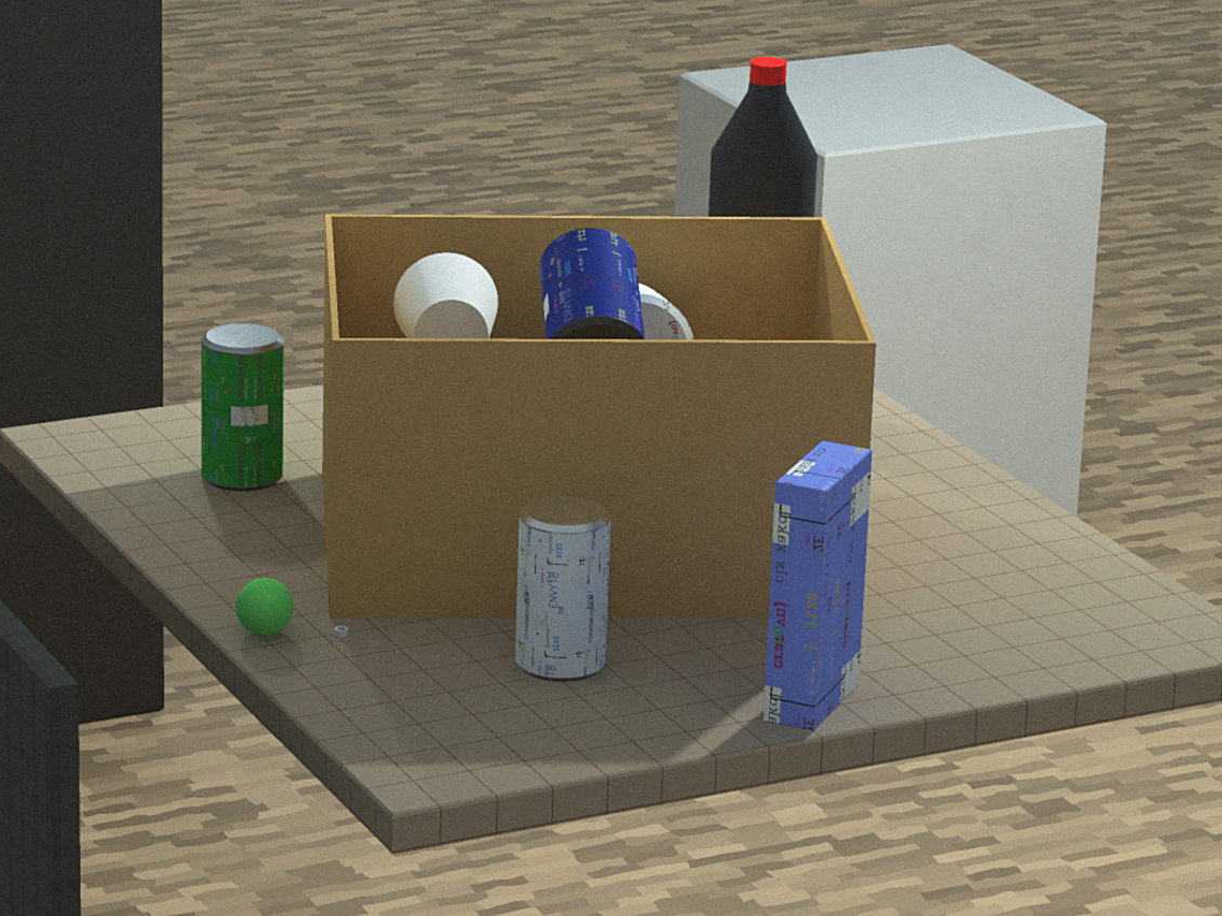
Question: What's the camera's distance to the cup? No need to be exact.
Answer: Estimated at 342 cm.

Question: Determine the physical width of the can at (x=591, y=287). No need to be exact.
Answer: Probably around 7 cm.

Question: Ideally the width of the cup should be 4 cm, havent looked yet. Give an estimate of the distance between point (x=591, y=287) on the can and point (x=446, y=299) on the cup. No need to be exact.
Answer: About 13 cm apart.

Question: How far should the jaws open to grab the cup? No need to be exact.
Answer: Probably around 8 cm.

